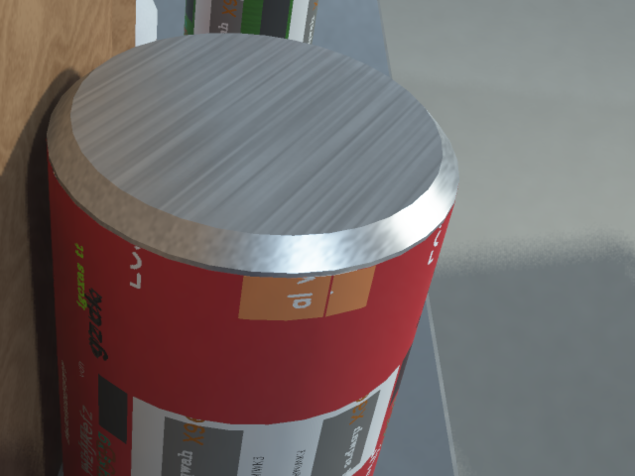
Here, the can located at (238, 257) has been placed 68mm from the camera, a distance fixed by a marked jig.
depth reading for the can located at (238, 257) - 68mm
